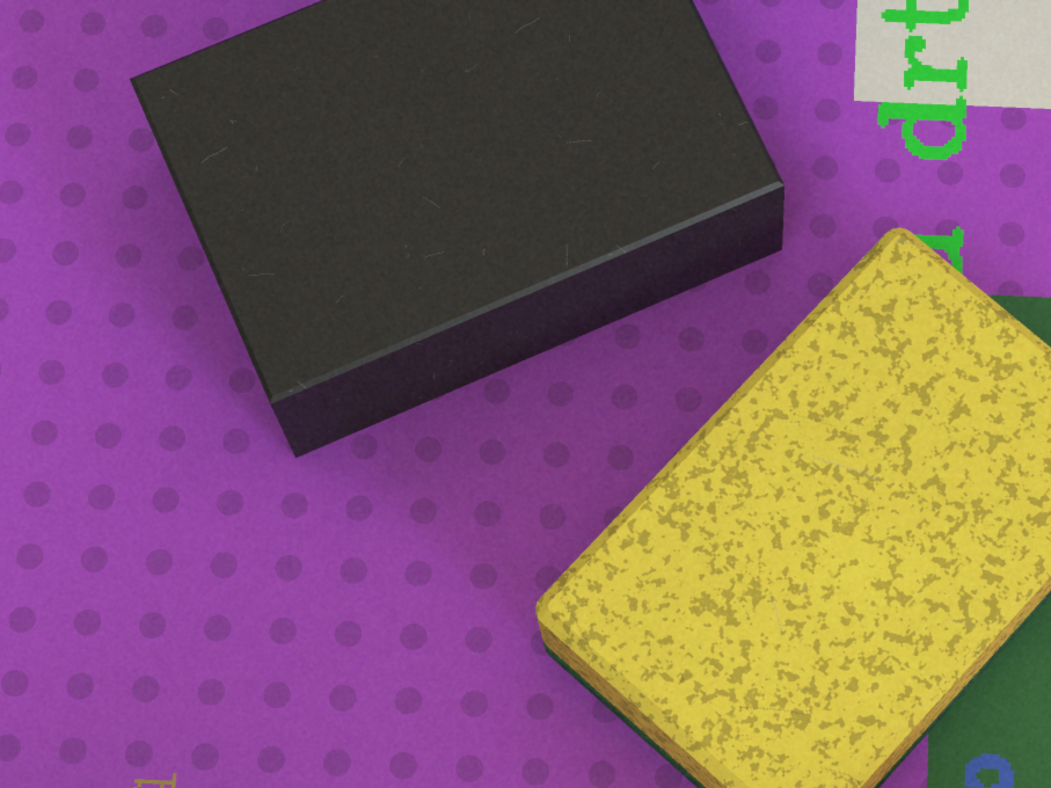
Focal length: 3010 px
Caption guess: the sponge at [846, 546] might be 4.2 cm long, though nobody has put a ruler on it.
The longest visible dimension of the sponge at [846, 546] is 8.9 cm.
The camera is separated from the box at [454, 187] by 47.9 cm.
